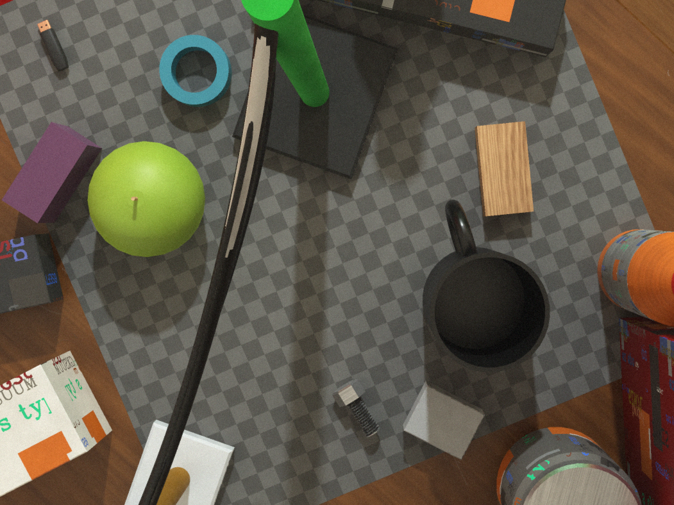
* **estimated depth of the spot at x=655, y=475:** 74.8 centimetres.
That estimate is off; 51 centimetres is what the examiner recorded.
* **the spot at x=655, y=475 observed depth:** 51 centimetres.
